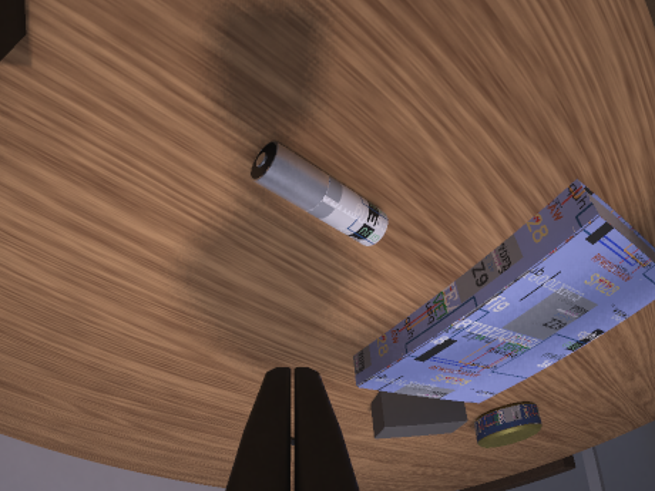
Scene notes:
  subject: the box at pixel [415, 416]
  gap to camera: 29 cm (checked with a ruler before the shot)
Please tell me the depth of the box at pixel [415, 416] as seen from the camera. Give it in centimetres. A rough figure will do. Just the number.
29
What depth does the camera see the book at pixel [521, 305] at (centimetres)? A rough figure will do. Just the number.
19
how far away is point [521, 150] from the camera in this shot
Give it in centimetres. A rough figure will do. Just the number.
14
